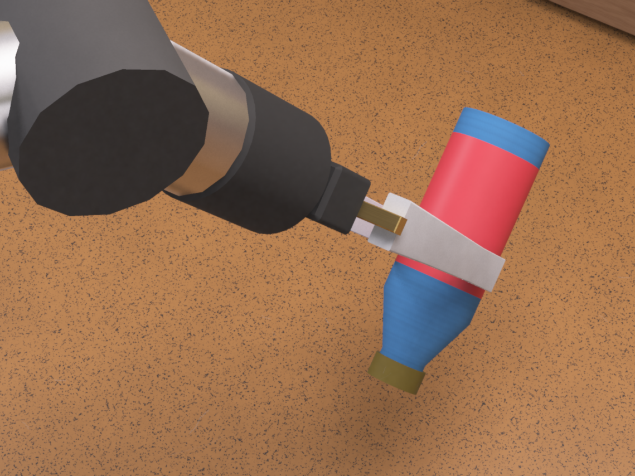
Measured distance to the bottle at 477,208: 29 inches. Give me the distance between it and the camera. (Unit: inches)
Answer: That's 29 inches.
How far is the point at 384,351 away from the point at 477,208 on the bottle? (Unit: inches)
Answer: It comes to 4 inches.
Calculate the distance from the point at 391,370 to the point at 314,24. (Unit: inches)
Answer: Straight line: 17 inches.
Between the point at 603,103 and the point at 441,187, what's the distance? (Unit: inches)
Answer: It comes to 14 inches.
